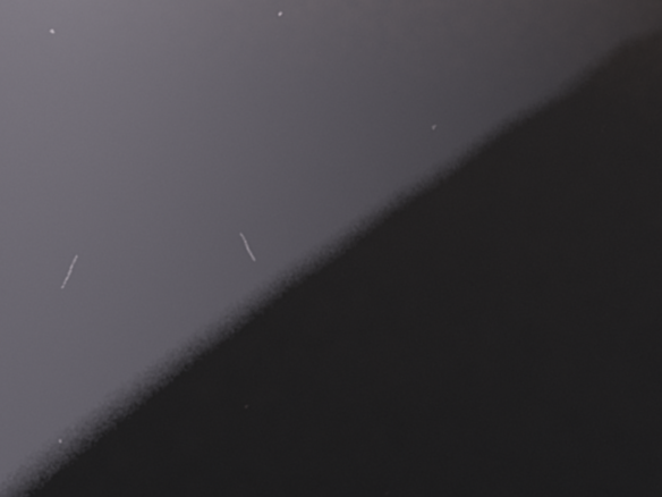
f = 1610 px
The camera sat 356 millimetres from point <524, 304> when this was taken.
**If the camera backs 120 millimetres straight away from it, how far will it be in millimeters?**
476 millimetres

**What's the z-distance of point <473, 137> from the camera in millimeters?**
roughly 342 millimetres

